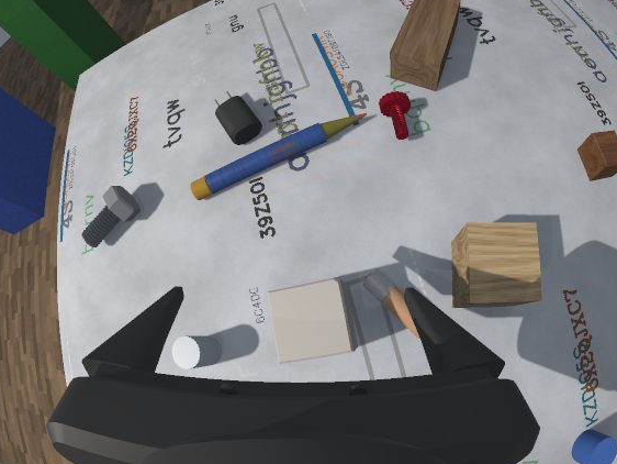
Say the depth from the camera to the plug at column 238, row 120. Around 24.6 cm
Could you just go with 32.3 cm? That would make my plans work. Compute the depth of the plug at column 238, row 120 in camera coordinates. Around 24.6 cm
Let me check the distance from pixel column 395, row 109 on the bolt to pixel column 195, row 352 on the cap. Around 21.7 cm
